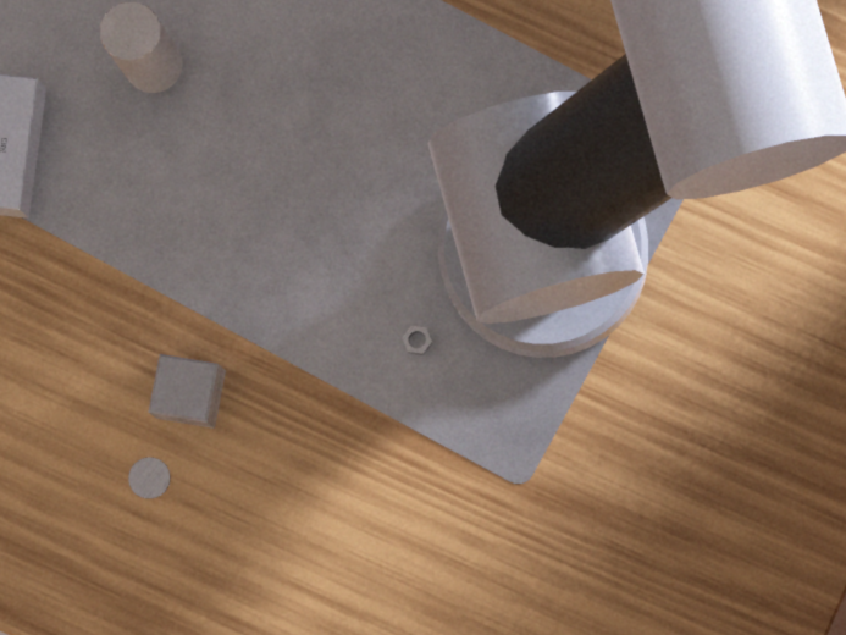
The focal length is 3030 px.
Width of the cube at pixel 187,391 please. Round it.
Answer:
Maybe 4 cm.
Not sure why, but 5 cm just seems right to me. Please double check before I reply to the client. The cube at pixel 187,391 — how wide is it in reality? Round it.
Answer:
Maybe 4 cm.
